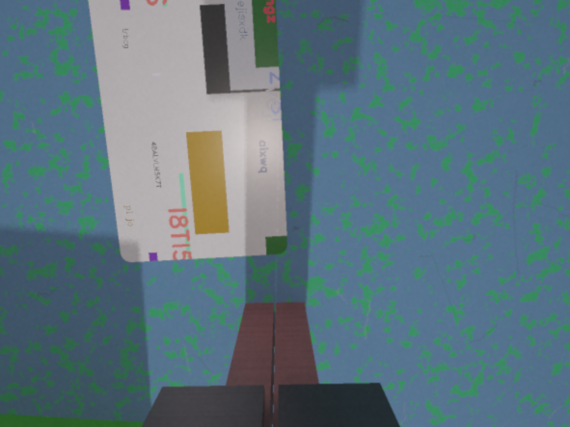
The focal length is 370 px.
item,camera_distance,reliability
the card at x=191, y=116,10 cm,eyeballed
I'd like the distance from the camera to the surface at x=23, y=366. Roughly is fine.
13 cm
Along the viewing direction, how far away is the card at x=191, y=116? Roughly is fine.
11 cm
